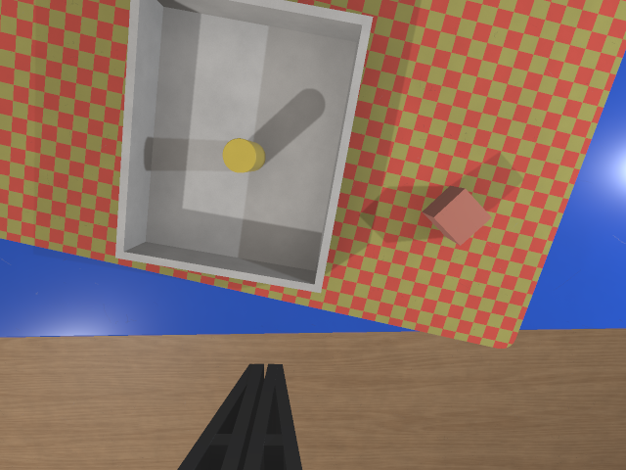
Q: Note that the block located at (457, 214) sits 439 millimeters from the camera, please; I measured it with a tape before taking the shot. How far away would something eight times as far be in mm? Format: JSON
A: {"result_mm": 3512}
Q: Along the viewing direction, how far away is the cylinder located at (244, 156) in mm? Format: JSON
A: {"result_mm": 404}
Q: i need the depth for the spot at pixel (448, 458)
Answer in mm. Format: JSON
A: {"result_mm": 1689}
